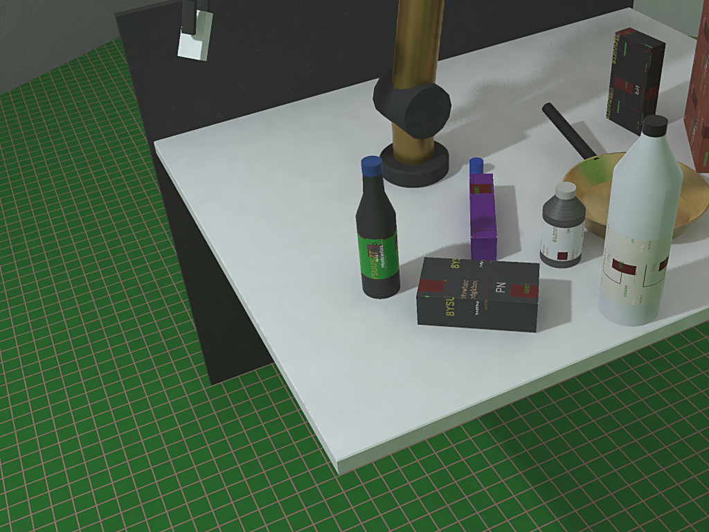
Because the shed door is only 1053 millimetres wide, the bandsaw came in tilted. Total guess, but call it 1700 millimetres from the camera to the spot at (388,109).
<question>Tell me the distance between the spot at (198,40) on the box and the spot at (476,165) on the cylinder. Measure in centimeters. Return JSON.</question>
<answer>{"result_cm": 57.4}</answer>
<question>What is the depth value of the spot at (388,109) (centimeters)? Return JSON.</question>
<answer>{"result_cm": 153}</answer>
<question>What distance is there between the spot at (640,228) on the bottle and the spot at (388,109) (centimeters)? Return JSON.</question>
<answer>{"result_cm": 54.5}</answer>
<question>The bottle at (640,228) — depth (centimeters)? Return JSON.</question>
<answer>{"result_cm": 115}</answer>
